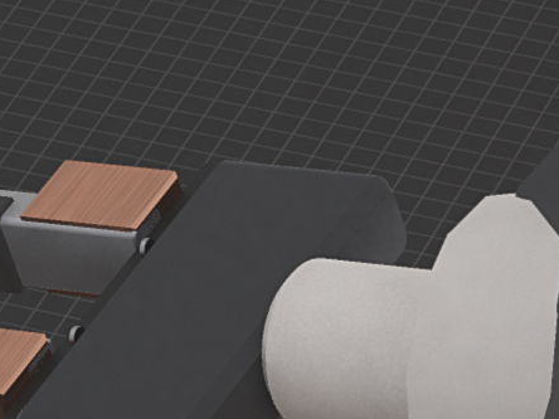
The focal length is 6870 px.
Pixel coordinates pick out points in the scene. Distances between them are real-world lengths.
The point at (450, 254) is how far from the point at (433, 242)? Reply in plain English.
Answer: I get 1.9 metres.
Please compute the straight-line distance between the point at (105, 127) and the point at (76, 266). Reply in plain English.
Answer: It comes to 1.88 metres.
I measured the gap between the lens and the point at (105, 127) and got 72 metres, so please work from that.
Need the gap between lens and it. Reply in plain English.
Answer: I think there's been a mix-up: it looks like 3.54 metres, not 72 metres.
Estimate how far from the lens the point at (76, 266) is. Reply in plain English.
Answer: Somewhere near 1.66 metres.
